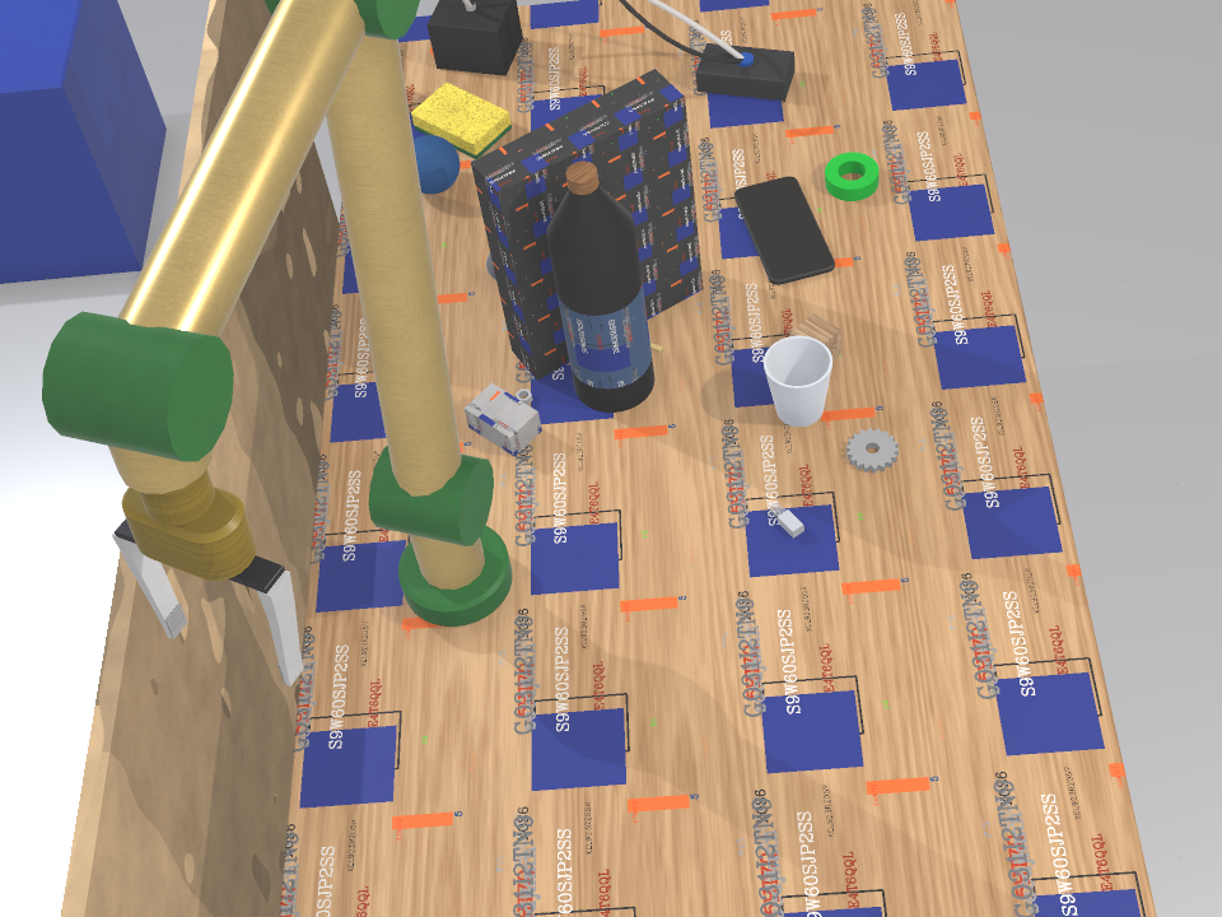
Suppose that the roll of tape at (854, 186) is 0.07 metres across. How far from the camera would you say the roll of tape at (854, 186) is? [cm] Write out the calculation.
Real size = 7.0 cm, as given
Endpoints: (825, 176), (877, 176)
Apparent size = 877 - 825 = 52 px
Focal length ~ 1890 px
Depth = focal length * real size / apparent size = 1890 * 7.0 / 52 = 254.4 cm
